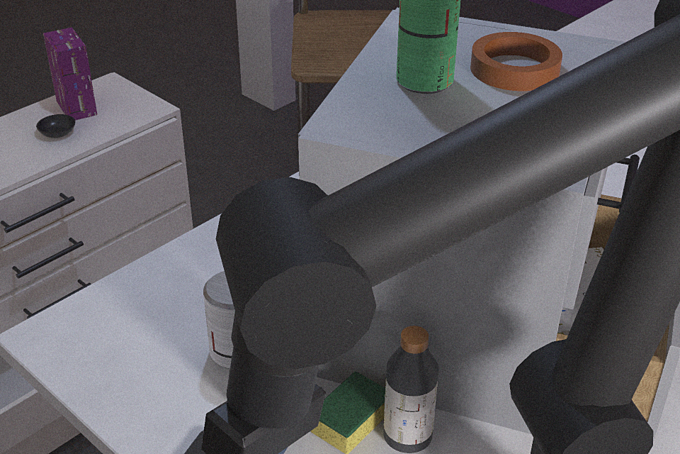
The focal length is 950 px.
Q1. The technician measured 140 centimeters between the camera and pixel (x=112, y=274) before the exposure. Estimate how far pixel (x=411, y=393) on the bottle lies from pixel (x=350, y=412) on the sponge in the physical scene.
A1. 9.9 centimeters

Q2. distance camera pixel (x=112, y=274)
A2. 140 centimeters

